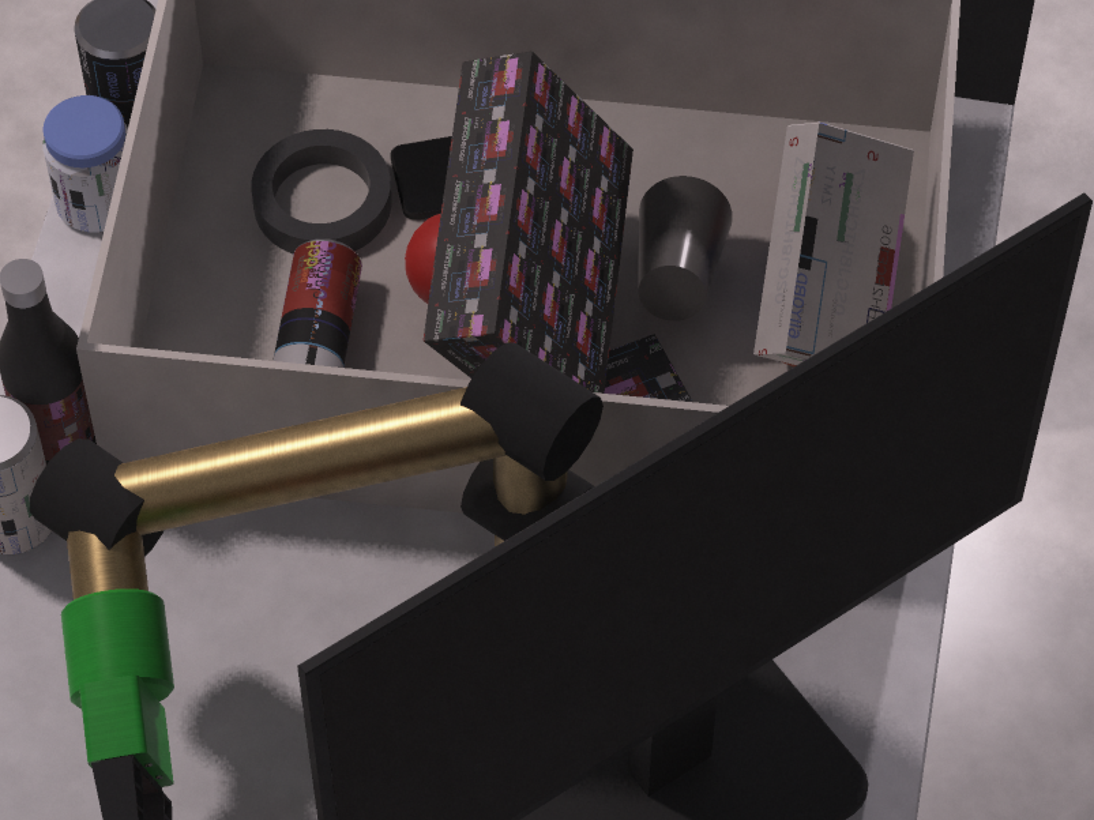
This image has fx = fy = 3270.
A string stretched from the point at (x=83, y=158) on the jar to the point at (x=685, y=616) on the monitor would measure 0.7 meters.
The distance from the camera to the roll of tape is 2.6 meters.
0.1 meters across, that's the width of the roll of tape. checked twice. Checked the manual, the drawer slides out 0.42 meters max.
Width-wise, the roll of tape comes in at 0.1 meters.
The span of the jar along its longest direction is 0.1 meters.
